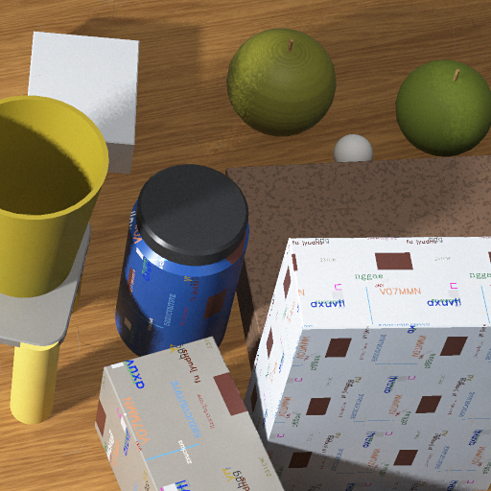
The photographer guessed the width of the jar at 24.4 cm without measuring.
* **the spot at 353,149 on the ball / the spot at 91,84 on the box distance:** 18.5 cm
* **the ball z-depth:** 131.1 cm
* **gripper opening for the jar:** 7 cm
